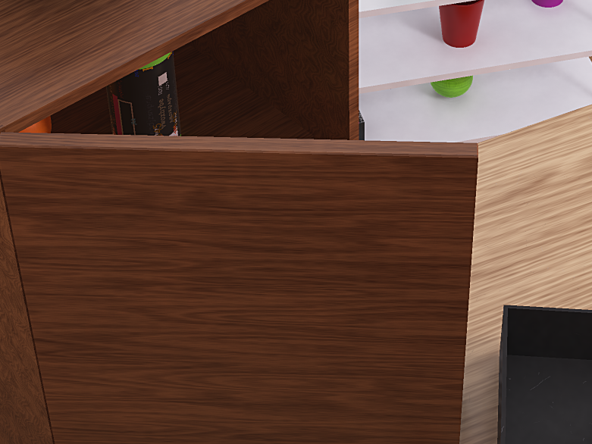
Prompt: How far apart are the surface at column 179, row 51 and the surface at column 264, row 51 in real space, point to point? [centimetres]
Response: 11.8

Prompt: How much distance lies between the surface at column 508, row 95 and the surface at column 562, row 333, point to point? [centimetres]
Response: 100.2

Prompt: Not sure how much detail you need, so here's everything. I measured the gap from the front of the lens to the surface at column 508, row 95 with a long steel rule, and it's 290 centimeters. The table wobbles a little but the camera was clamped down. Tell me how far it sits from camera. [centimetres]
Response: 290

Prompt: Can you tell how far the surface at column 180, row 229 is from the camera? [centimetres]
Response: 119

